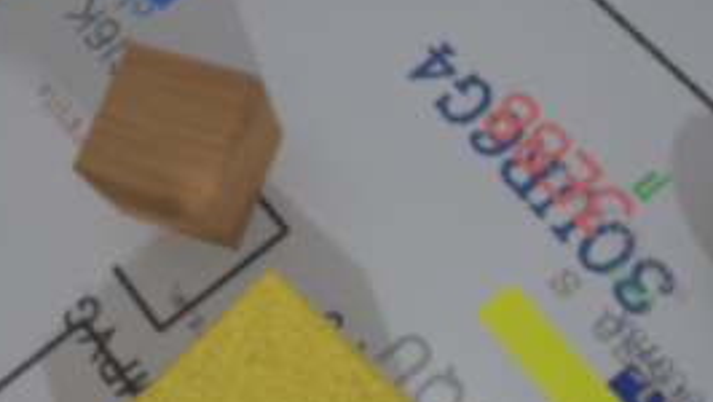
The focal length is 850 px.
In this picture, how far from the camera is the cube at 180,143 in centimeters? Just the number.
22.8
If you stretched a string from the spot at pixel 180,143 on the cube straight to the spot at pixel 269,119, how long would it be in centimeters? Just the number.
3.3
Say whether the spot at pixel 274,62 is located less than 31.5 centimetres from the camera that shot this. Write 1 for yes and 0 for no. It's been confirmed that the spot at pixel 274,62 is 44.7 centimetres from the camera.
0
